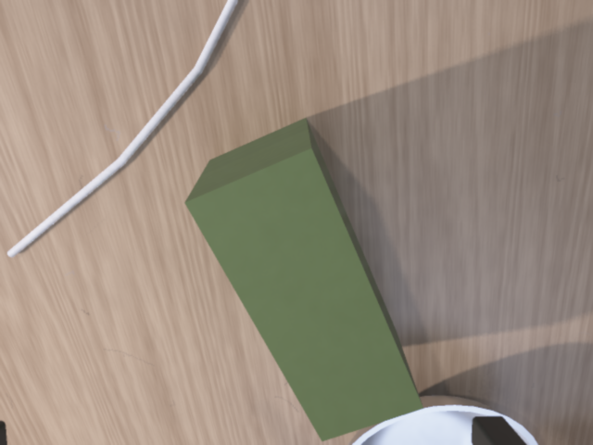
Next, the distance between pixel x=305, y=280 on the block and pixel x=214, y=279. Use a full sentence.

Taking depth into account, pixel x=305, y=280 on the block and pixel x=214, y=279 are 66 millimeters apart.

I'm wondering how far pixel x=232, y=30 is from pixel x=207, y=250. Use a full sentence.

From pixel x=207, y=250 to pixel x=232, y=30 it is 88 millimeters.

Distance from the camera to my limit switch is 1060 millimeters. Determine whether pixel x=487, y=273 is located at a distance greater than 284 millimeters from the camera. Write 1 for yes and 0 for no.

0

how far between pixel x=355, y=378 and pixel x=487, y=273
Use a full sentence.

The straight-line distance between pixel x=355, y=378 and pixel x=487, y=273 is 81 millimeters.

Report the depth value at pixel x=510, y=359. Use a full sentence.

The camera sees pixel x=510, y=359 at a depth of 220 millimeters.

